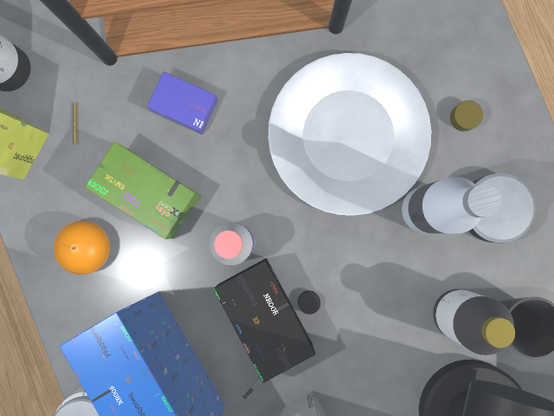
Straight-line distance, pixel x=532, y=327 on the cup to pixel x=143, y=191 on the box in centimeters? From pixel x=532, y=327 on the cup to pixel x=143, y=191 on the box it is 50.2 centimetres.
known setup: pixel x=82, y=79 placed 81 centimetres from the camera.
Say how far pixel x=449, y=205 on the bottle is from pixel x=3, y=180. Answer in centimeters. From pixel x=449, y=205 on the bottle to pixel x=3, y=180 it is 54.8 centimetres.
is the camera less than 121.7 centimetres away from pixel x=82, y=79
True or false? True.
